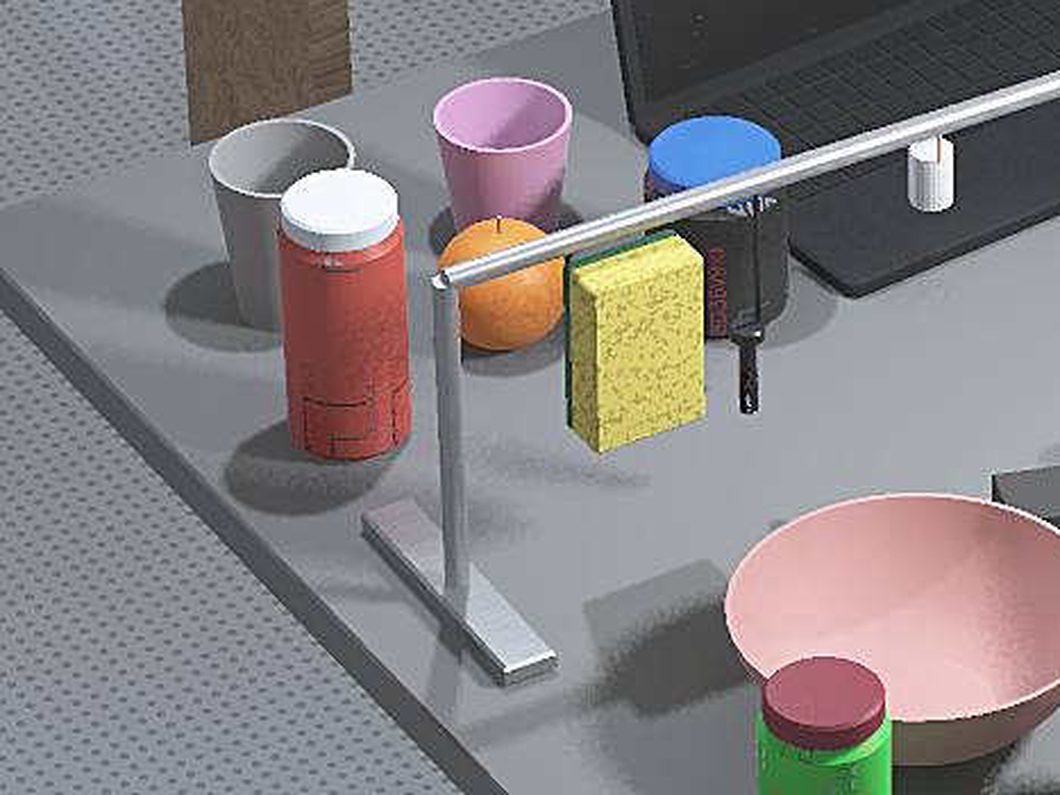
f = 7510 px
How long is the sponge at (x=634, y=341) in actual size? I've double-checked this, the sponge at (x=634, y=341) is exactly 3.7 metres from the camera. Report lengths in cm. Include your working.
Depth = 370.0 cm, as given
Edges: (633, 241), (633, 441)
Size in pixels = 441 − 241 = 200 px
True size = depth × size in pixels / focal length = 370.0 × 200 / 7510 = 9.9 cm
